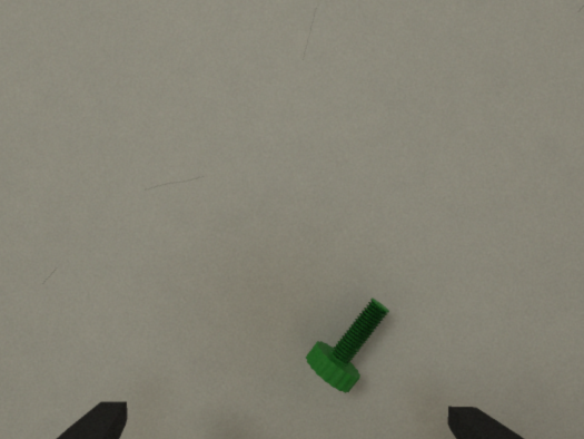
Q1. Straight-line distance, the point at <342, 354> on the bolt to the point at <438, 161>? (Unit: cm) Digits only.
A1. 7.7

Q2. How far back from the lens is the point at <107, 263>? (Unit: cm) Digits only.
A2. 18.9

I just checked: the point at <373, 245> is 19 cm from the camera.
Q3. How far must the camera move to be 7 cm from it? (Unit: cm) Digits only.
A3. 12

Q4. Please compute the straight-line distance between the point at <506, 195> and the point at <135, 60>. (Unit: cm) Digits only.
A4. 14.2

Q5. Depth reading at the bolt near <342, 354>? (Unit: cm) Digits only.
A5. 18.1

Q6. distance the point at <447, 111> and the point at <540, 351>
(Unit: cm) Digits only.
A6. 9.4

